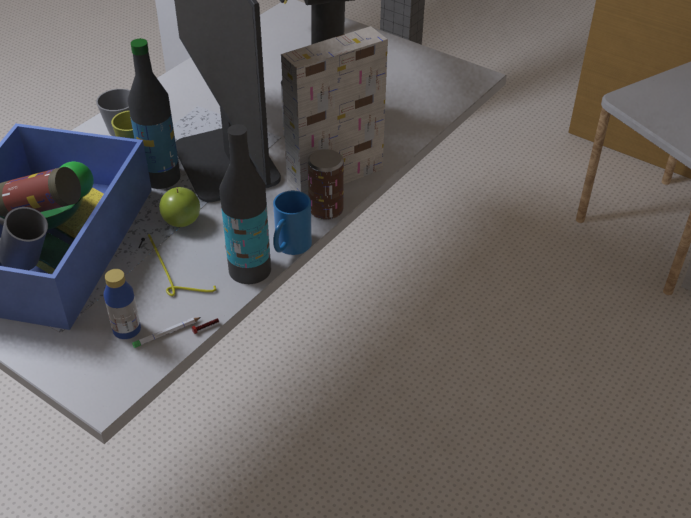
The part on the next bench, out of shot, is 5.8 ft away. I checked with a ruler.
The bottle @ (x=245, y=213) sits 4.9 ft from the camera.
